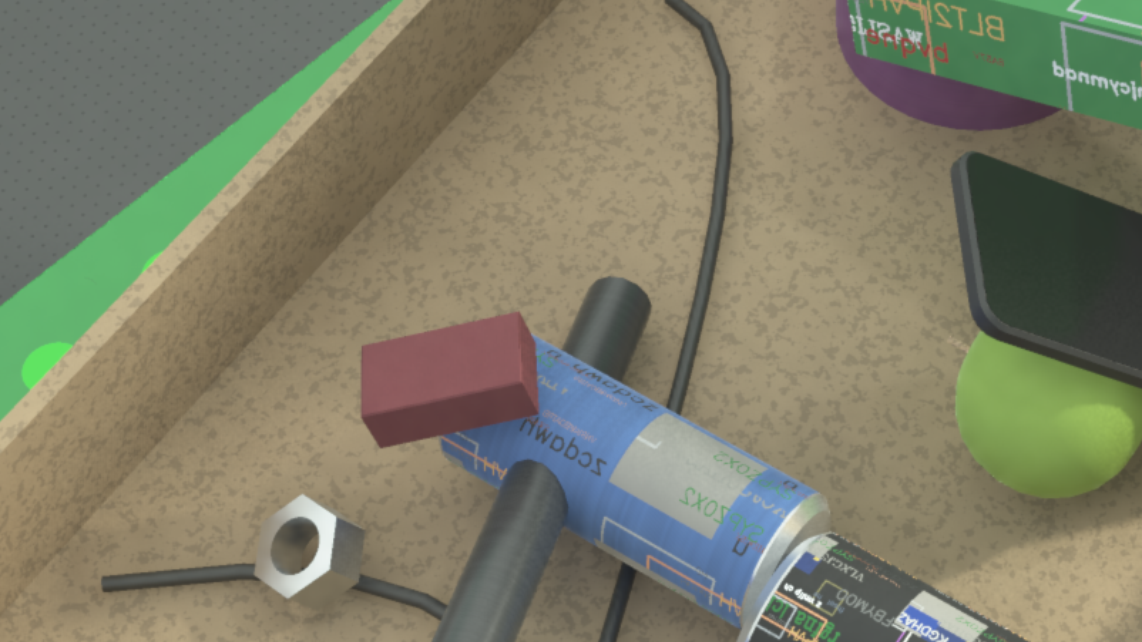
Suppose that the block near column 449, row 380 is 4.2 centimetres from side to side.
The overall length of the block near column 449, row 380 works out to 7.2 centimetres.
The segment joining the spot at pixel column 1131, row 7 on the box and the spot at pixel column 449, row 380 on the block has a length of 32 centimetres.
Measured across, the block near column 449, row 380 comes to 4.2 centimetres.
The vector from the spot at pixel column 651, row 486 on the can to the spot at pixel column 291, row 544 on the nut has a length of 16 centimetres.
